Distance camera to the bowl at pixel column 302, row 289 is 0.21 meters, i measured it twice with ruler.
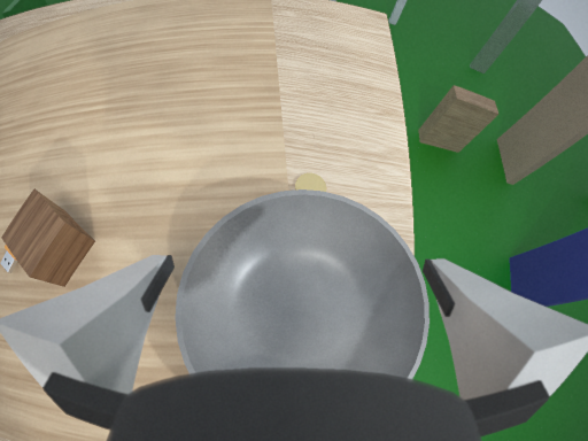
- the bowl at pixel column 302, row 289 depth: 0.21 meters
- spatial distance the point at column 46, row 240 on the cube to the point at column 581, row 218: 3.065 meters
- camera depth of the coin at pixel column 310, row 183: 0.242 meters
